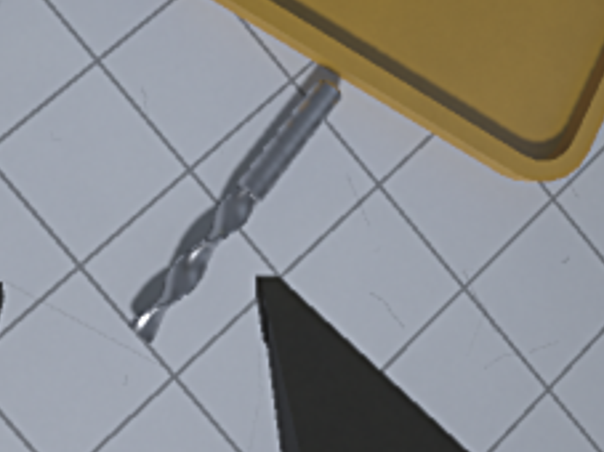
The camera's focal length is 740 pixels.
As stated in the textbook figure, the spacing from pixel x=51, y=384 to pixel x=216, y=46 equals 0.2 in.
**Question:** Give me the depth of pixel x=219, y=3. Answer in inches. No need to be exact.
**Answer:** 10 in

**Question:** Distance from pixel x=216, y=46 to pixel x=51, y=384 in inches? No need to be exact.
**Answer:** Roughly 5 in. The 0.2 in figure must have the wrong number or unit.

